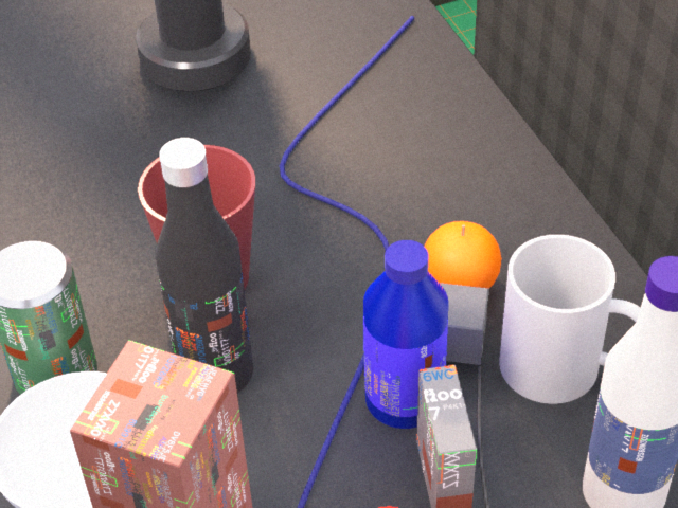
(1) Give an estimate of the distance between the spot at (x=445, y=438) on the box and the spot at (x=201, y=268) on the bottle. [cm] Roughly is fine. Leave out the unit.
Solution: 20
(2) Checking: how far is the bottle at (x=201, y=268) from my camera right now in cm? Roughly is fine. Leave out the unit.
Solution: 92
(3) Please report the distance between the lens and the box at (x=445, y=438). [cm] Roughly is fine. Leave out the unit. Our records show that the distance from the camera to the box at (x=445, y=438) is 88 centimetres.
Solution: 88
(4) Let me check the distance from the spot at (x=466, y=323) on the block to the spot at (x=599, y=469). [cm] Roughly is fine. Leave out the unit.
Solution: 16
